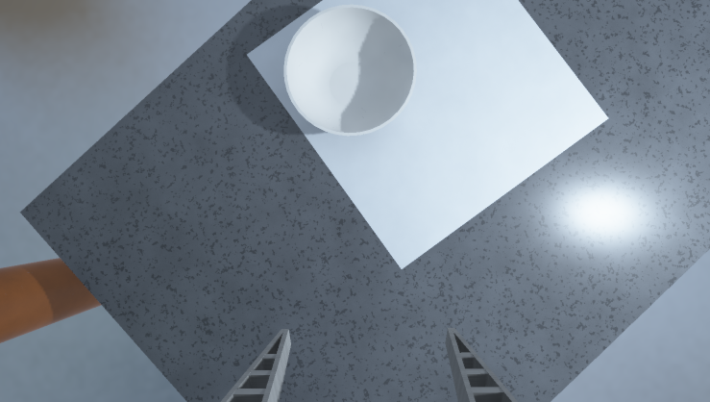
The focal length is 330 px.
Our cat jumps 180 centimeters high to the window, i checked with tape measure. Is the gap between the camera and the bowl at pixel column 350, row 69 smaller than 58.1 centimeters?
yes
